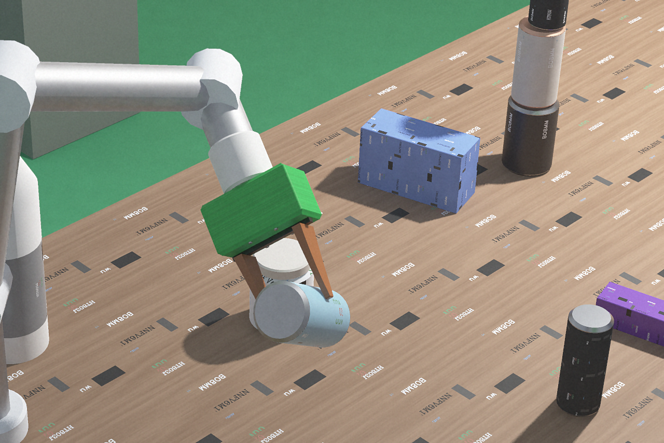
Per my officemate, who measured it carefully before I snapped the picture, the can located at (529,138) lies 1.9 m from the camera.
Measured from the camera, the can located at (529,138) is 1.9 m away.
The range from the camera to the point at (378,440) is 1.54 m.
